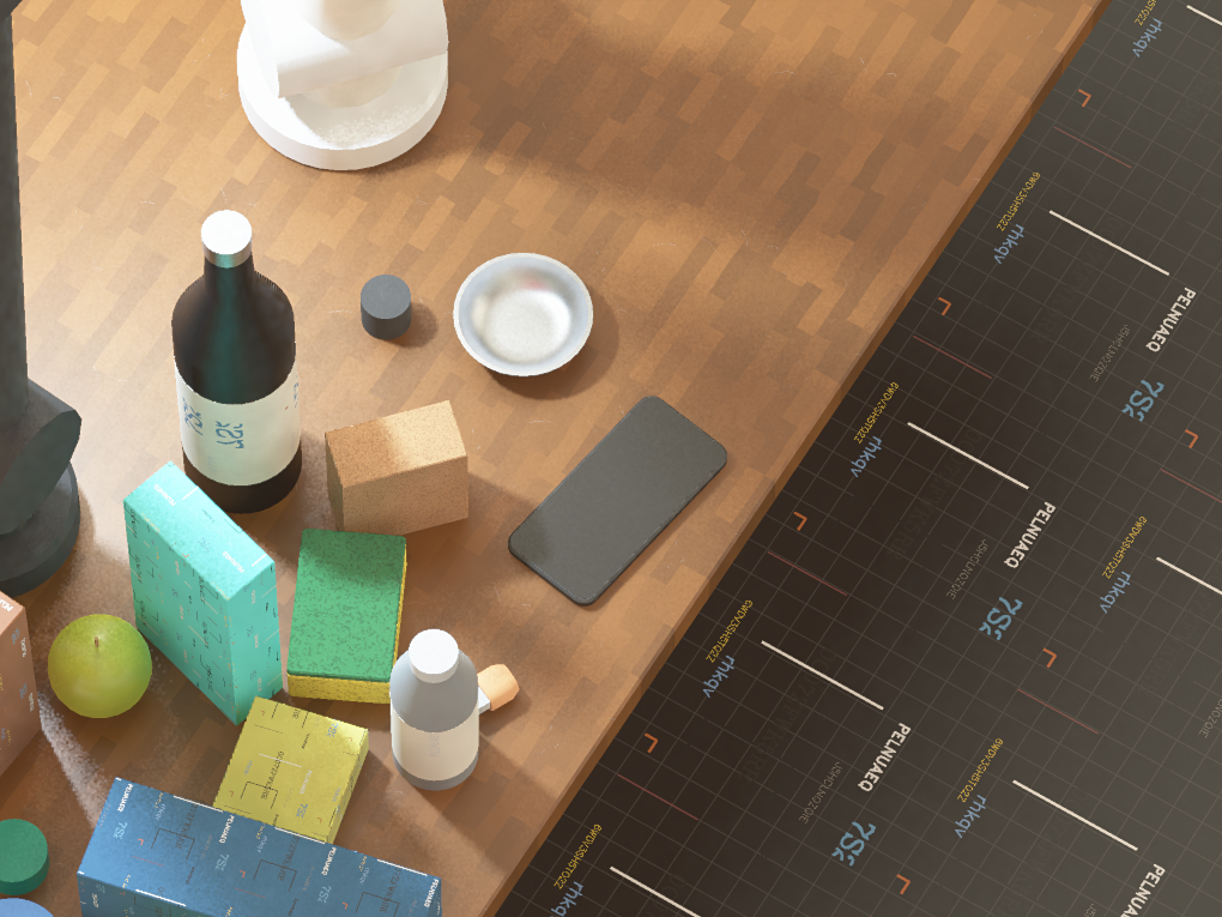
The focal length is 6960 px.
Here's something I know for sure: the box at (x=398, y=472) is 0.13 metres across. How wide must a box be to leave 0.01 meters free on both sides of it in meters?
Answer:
That comes to 0.15 meters.
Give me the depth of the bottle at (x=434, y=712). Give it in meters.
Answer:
Depth: 5.9 meters.
